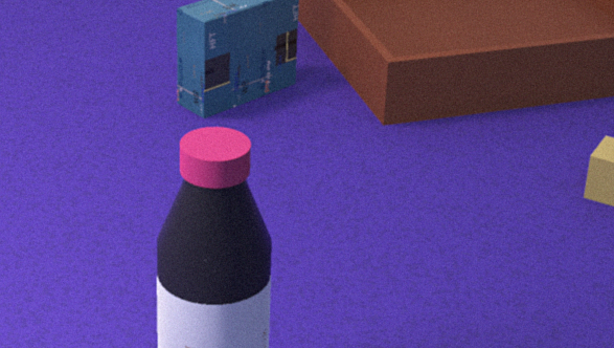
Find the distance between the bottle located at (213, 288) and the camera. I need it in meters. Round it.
Approx. 0.6 m
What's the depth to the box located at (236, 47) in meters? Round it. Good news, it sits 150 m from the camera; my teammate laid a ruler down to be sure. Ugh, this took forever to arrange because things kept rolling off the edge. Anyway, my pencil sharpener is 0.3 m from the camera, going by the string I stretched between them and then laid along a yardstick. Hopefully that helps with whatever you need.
That 150 m doesn't fit this picture. I'd estimate 0.95 m.
